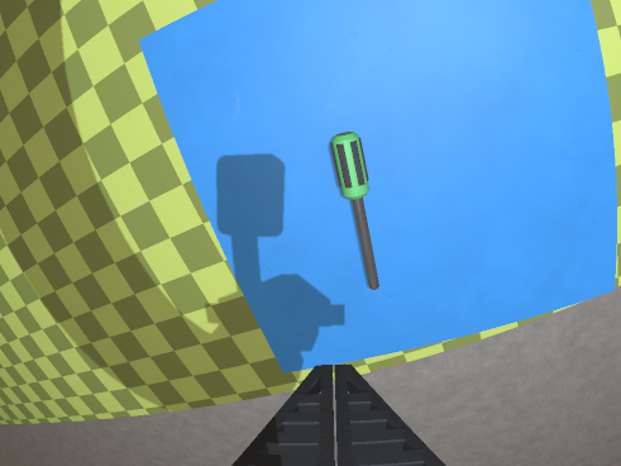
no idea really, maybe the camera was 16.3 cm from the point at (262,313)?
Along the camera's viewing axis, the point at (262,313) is 35.4 cm out.
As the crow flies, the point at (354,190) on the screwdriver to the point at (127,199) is 20 cm.
